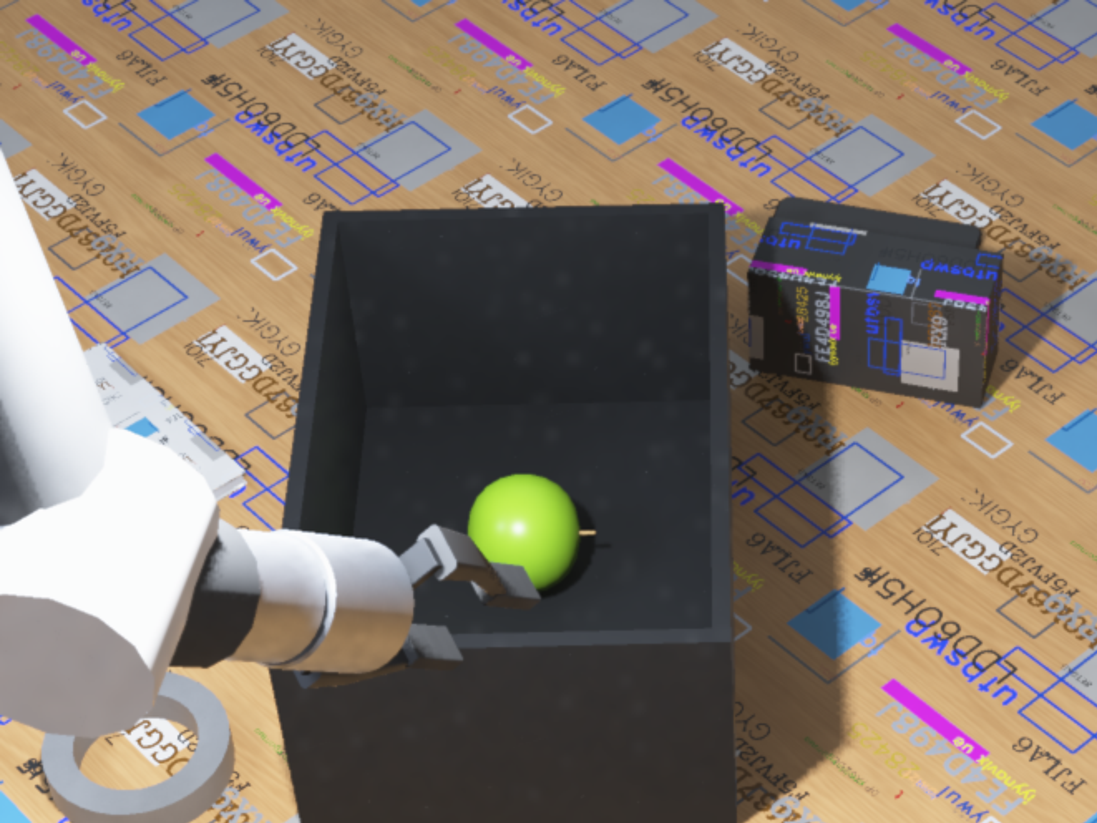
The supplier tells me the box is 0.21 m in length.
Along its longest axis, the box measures 0.21 m.
